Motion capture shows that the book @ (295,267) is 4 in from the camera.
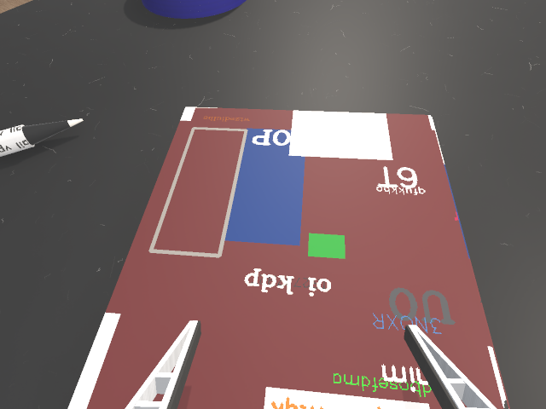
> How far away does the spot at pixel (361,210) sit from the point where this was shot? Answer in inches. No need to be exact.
4 in.
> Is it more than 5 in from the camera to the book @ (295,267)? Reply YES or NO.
NO.
